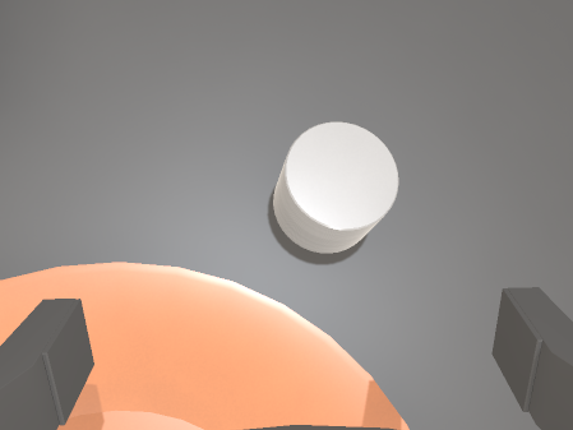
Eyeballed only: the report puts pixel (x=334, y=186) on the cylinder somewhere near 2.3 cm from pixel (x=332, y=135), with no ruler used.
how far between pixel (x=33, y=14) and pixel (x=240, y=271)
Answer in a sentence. The vector from pixel (x=33, y=14) to pixel (x=240, y=271) has a length of 13.3 cm.
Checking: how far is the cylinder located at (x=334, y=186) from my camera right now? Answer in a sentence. The distance from the camera to the cylinder located at (x=334, y=186) is 18.3 cm.
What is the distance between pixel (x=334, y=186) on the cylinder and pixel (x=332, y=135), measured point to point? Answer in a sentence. As the crow flies, pixel (x=334, y=186) on the cylinder to pixel (x=332, y=135) is 1.9 cm.
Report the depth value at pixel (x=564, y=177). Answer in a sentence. The distance between the lens and pixel (x=564, y=177) is 23.5 cm.
